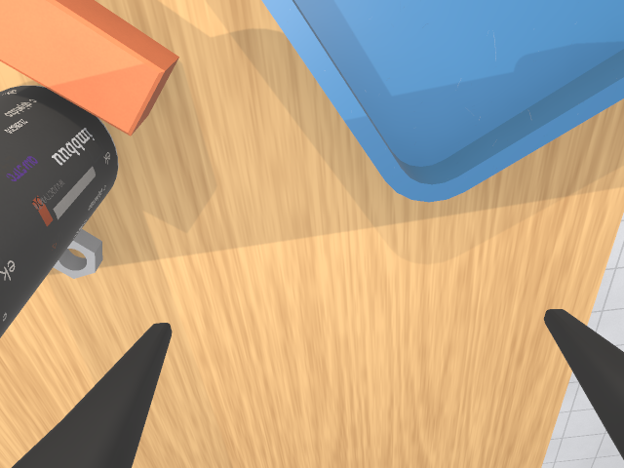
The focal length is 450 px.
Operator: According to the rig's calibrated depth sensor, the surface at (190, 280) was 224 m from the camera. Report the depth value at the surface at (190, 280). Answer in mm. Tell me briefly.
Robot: Roughly 224 mm. The 224 m figure must have the wrong number or unit.
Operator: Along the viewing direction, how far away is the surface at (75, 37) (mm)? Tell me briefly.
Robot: Approximately 139 mm.
